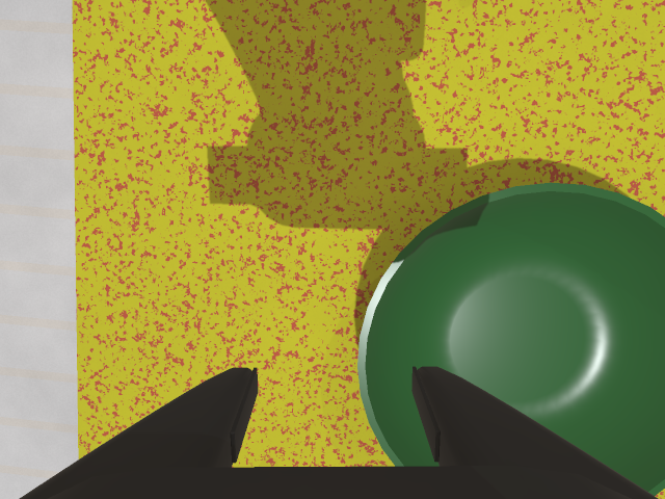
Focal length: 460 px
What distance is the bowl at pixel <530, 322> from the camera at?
202 mm
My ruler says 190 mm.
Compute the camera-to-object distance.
190 mm
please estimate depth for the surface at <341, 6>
180 mm
